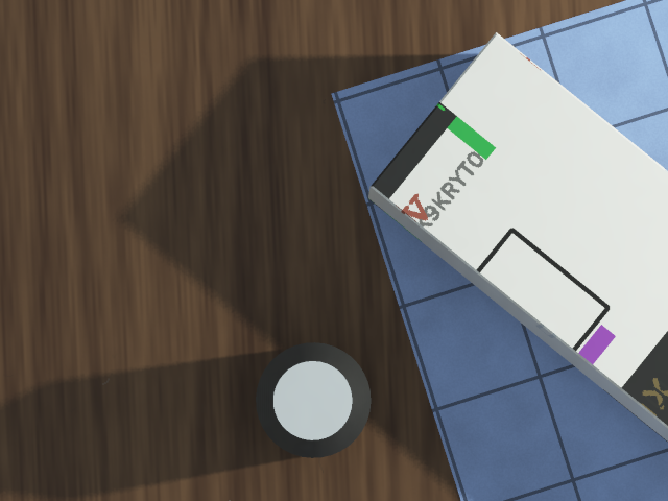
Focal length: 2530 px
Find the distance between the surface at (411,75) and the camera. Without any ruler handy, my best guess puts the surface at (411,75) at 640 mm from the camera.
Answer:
around 1058 mm
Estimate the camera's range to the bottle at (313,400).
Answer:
around 960 mm
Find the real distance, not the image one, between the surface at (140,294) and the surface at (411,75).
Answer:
around 146 mm
